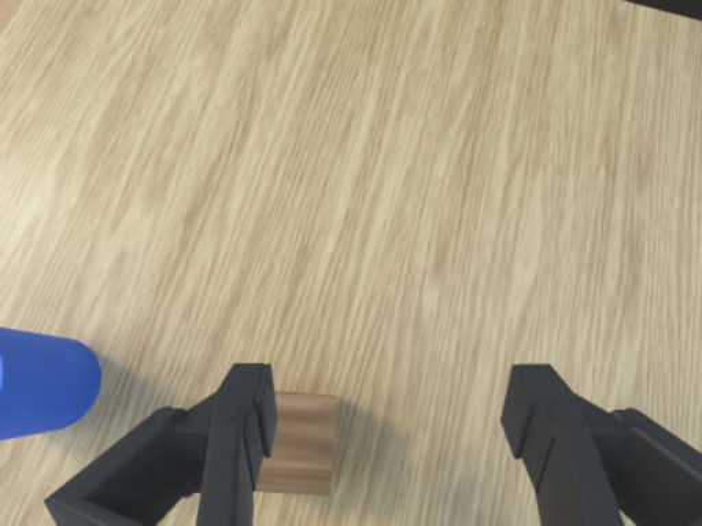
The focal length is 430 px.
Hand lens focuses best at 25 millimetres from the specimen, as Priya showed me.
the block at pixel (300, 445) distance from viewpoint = 166 millimetres
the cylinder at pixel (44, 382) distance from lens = 160 millimetres
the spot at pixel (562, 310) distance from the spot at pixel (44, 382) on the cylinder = 231 millimetres
